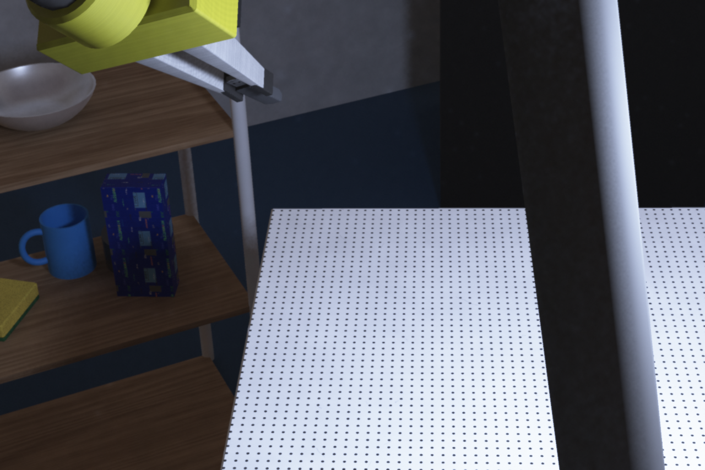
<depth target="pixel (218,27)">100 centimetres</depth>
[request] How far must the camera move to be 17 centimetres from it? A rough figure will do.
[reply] 83 centimetres.
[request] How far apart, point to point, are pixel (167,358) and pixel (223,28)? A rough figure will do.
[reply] 164 centimetres.
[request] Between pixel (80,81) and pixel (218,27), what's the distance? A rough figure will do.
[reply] 110 centimetres.
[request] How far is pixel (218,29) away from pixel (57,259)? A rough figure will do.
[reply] 128 centimetres.
